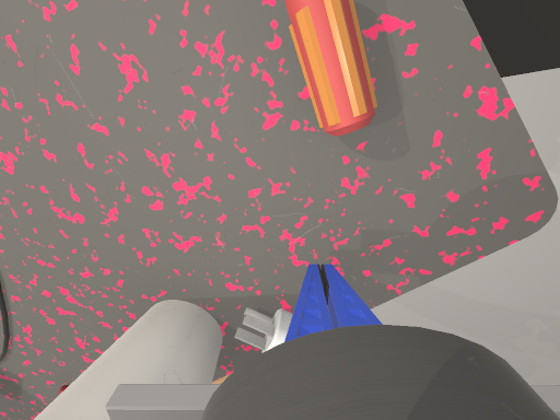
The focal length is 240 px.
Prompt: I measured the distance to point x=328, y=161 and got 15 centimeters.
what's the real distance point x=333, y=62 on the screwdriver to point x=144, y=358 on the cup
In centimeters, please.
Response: 20

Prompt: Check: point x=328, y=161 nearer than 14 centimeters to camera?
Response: No

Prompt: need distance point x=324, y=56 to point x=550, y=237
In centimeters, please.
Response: 195

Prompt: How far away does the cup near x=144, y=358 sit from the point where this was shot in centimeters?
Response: 16

